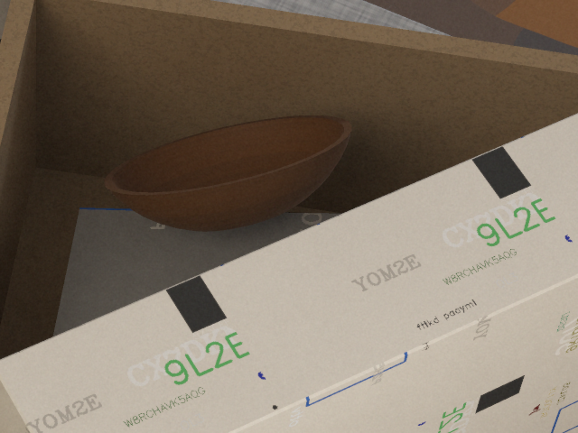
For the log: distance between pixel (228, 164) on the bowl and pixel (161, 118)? Approximately 4.8 centimetres.
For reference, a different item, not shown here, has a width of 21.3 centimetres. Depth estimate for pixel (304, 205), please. 103.9 centimetres, roughly.
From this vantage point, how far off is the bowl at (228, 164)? 96.8 centimetres from the camera.
